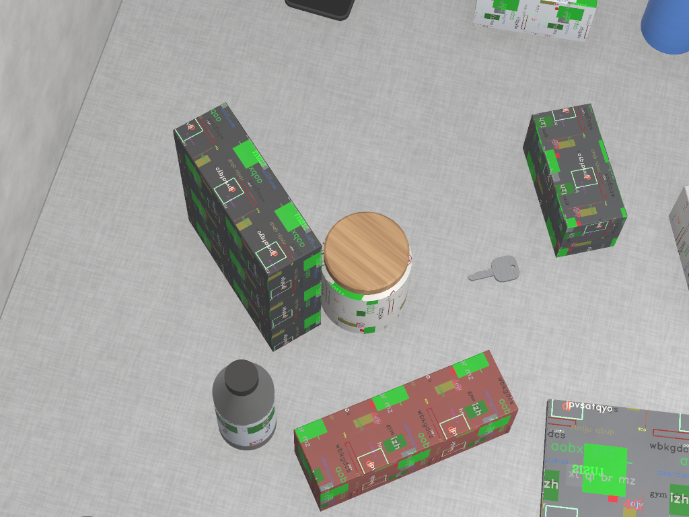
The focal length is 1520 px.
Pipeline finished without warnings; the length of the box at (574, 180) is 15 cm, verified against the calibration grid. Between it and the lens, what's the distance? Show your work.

Physical size ≈ 15.0 cm (as stated)
Edge pixels: (553, 111), (595, 249)
Apparent size = sqrt((595 - 553)^2 + (249 - 111)^2) = 144 px
Depth = focal length * physical size / apparent size = 1520 * 15.0 / 144 = 158.3 cm
